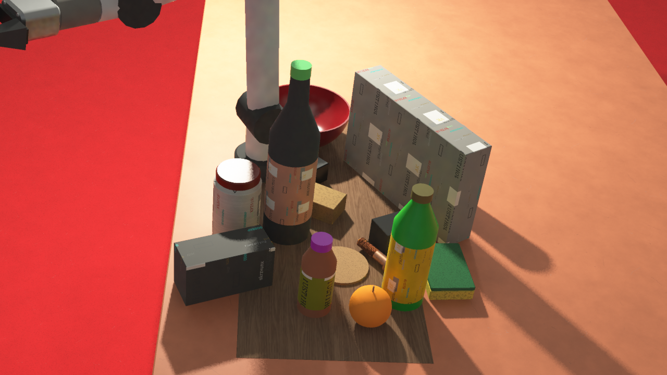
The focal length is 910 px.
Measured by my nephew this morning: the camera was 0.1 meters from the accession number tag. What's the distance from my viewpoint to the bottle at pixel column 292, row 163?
1.3 meters.

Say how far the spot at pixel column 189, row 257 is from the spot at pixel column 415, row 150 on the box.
0.4 meters.

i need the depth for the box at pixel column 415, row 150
1.5 meters.

